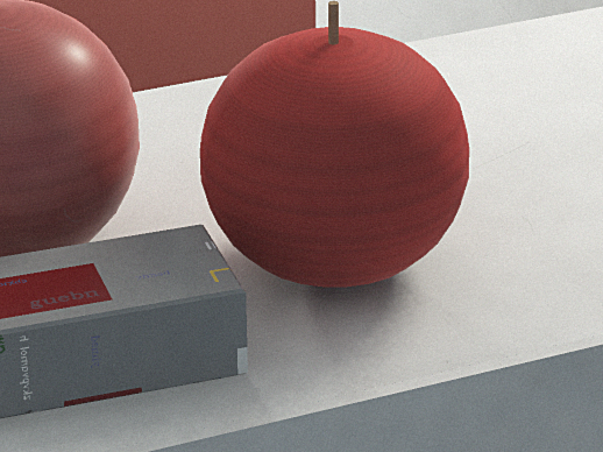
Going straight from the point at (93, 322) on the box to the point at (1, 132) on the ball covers 0.05 m.
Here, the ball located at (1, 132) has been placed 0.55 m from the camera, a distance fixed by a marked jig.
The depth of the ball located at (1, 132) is 0.55 m.
